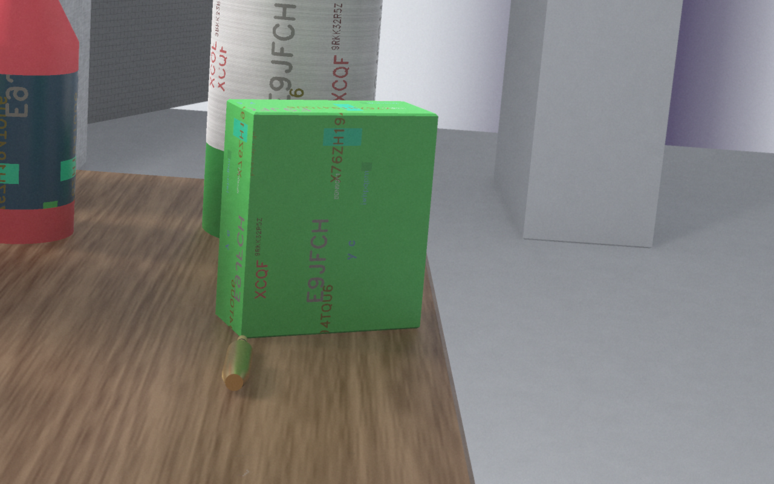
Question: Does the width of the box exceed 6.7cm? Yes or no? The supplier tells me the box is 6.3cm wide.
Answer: No

